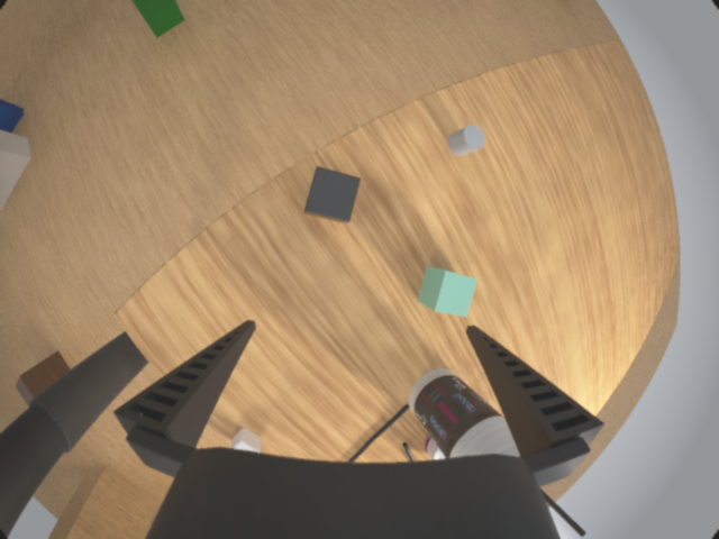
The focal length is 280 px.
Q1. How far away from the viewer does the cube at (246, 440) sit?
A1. 21.6 centimeters.

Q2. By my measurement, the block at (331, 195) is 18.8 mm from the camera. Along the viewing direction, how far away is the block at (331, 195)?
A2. That 18.8 mm doesn't fit this picture. I'd estimate 18.8 centimeters.

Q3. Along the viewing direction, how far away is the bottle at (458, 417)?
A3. 19.3 centimeters.

